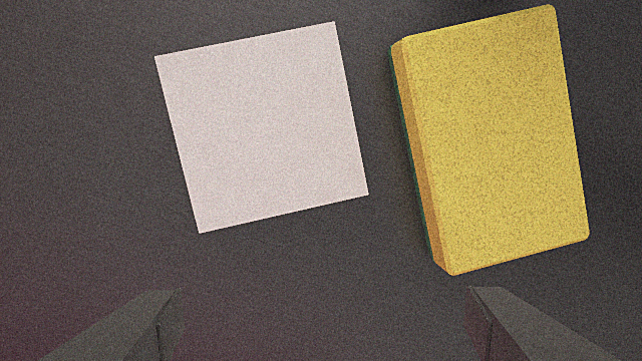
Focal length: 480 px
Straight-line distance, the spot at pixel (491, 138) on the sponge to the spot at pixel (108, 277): 0.197 m.
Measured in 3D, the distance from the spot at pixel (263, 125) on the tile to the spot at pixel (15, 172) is 0.119 m.
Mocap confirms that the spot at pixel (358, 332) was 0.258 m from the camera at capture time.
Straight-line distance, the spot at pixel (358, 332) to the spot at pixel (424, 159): 0.101 m.
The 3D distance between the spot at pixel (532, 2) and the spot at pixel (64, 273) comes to 0.271 m.
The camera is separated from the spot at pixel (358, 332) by 0.258 m.
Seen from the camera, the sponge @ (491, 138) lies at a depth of 0.224 m.
